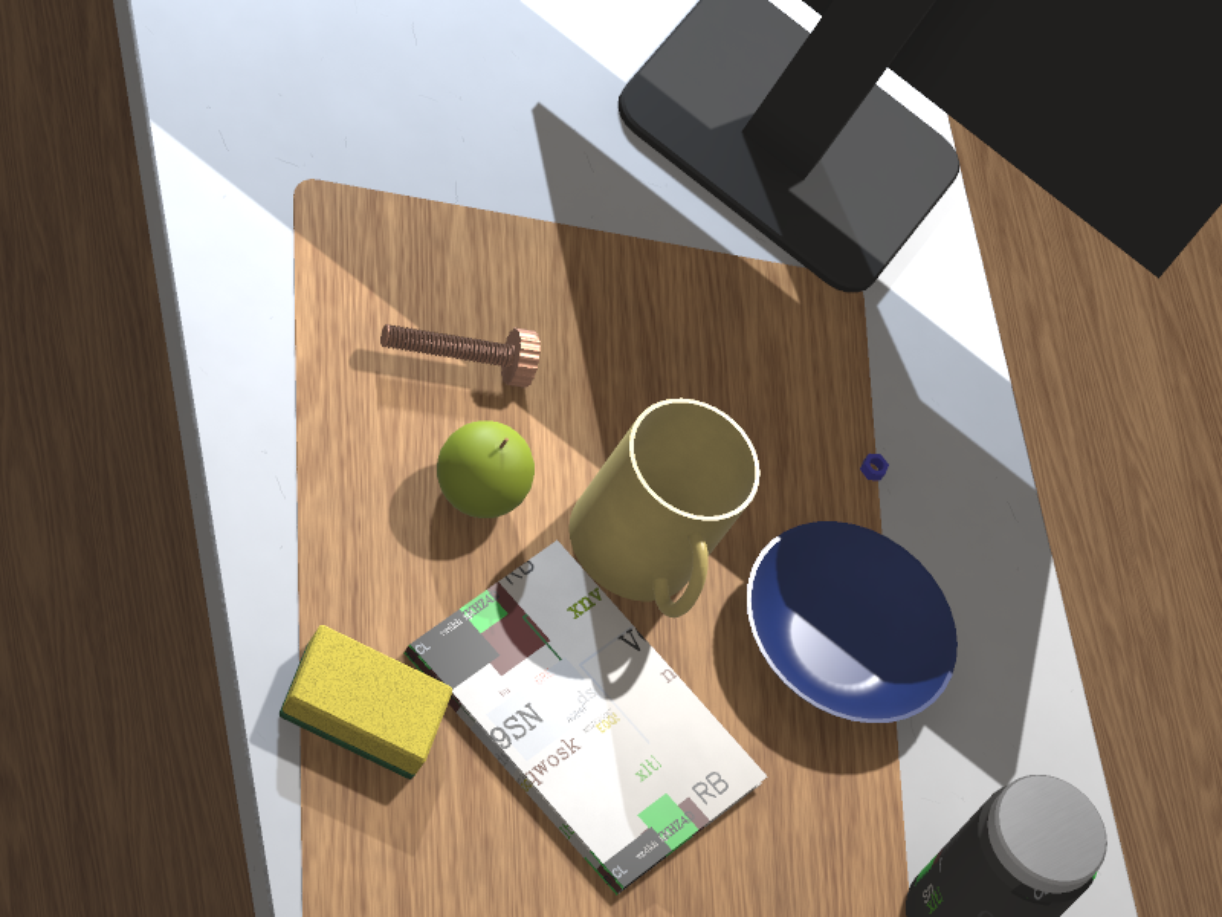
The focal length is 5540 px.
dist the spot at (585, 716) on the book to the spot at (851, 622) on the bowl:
0.22m
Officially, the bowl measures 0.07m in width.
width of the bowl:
0.07m
